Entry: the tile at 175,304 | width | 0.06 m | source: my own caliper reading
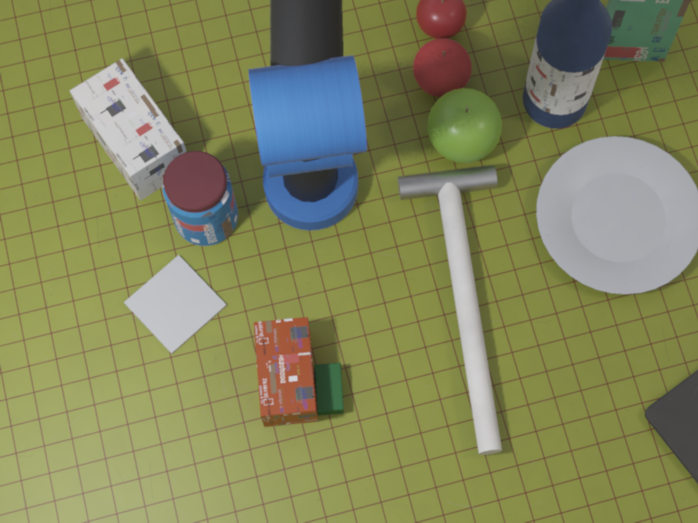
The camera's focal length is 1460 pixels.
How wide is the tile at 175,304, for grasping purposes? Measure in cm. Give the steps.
True size = 6.0 cm (as stated)
So the width is 6.0 cm.
